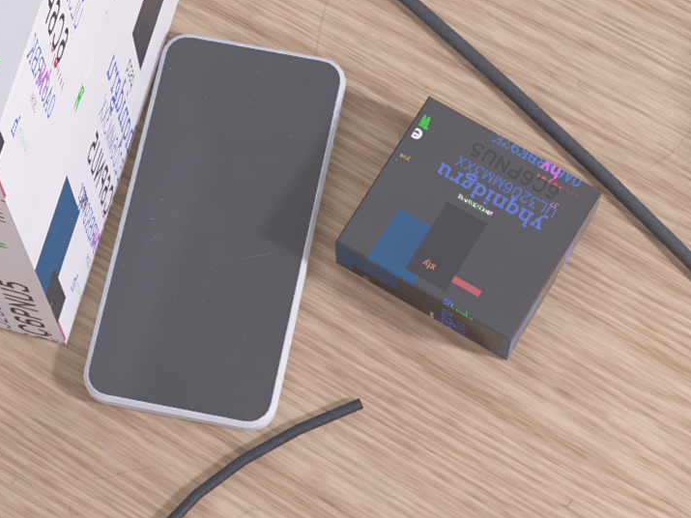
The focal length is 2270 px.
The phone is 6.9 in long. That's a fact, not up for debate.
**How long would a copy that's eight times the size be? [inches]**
55.2

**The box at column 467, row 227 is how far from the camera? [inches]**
38.4

